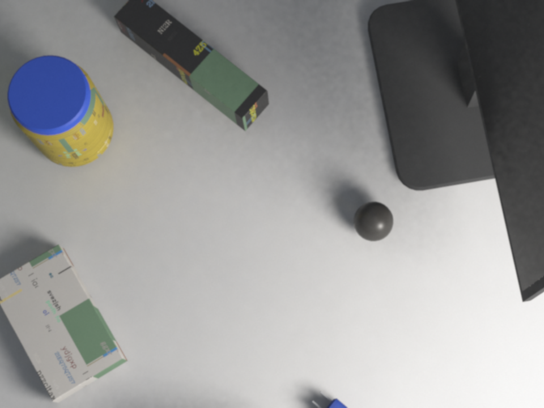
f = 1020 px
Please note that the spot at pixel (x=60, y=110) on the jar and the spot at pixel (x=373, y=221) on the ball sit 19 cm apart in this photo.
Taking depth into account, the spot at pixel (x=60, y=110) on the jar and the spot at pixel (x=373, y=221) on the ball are 19 cm apart.
